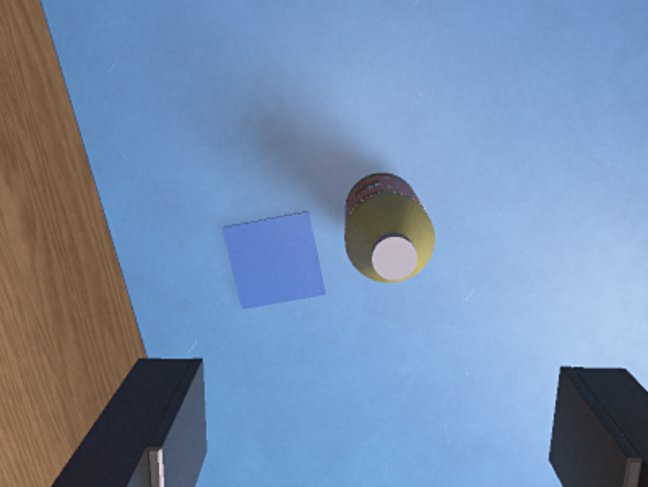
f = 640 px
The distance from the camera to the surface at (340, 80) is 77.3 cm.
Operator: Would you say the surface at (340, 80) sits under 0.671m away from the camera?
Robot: No.
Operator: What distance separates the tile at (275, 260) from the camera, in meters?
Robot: 0.828m.
